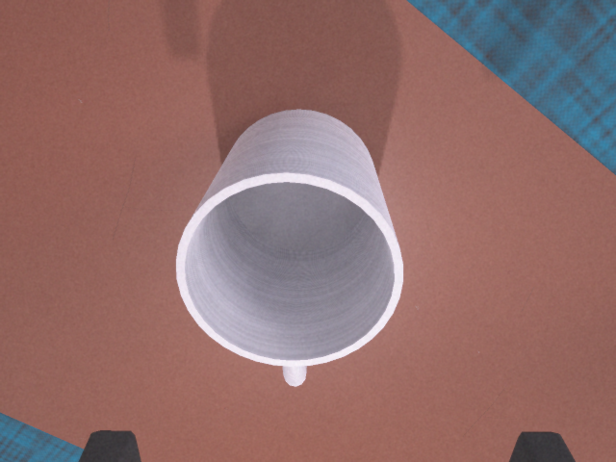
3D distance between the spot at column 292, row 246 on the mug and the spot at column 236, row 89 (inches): 3.4
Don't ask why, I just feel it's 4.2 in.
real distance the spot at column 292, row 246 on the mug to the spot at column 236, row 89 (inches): 3.4
